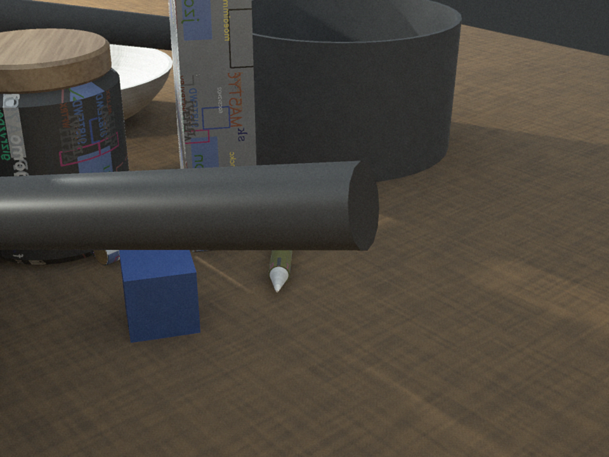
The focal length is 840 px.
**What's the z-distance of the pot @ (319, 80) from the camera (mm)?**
Roughly 529 millimeters.

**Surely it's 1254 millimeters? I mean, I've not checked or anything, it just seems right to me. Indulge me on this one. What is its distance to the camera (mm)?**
Roughly 529 millimeters.

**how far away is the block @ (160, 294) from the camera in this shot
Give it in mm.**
Roughly 385 millimeters.

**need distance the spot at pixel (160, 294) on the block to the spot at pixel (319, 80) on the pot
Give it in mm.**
Roughly 204 millimeters.

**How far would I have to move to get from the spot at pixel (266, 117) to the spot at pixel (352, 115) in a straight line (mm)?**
Roughly 59 millimeters.

